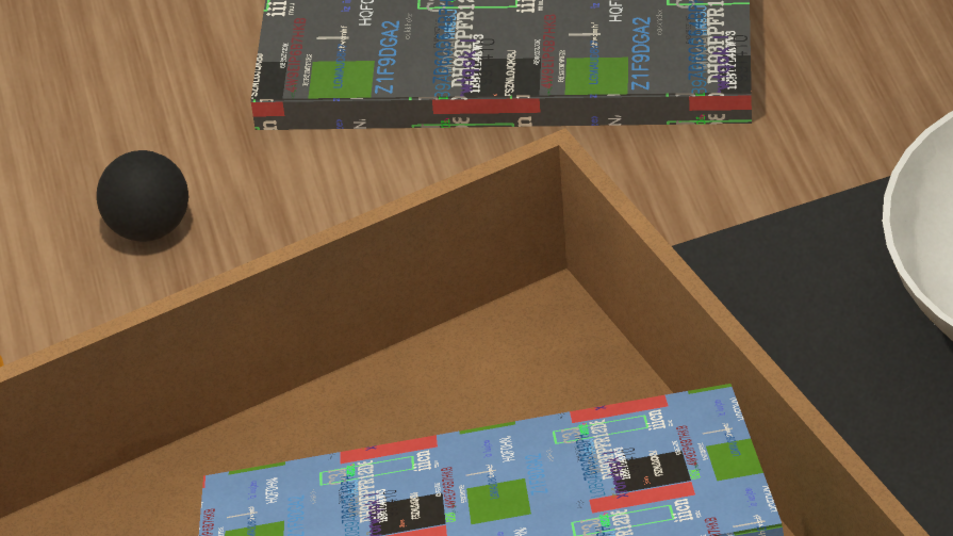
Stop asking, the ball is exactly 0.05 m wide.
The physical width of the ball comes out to 0.05 m.
